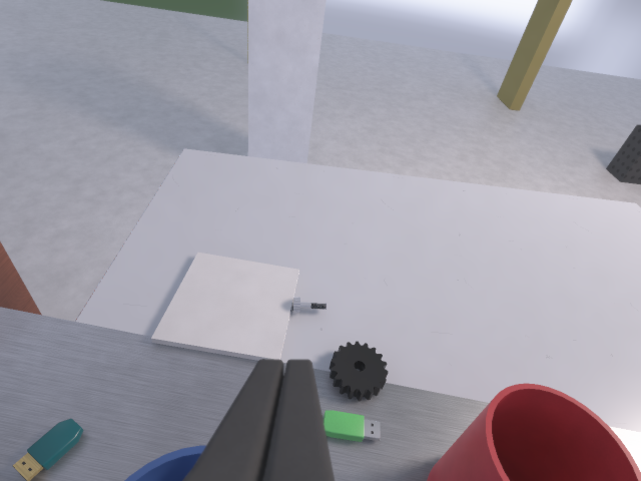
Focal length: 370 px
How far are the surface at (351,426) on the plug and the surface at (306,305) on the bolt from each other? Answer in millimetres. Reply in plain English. Straight line: 110mm.
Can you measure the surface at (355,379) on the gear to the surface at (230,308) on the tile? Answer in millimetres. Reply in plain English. My estimate is 123mm.
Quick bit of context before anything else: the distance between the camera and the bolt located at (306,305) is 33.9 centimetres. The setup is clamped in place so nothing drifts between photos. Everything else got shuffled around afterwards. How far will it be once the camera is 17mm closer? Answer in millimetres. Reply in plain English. It works out to 322mm.
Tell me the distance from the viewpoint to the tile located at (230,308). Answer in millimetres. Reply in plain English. The camera is 329mm from the tile located at (230,308).
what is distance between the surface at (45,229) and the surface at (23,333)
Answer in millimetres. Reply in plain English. Straight line: 1219mm.
